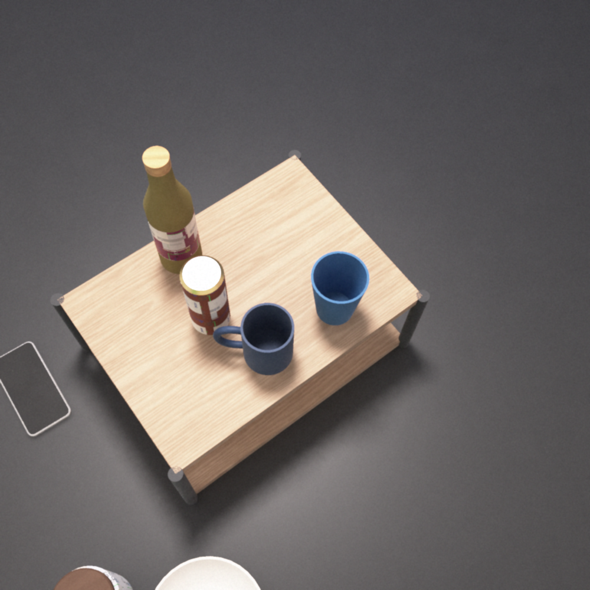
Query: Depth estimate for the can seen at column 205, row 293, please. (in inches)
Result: 33.1 inches
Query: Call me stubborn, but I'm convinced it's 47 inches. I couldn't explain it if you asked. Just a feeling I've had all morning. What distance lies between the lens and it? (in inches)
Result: 33.1 inches
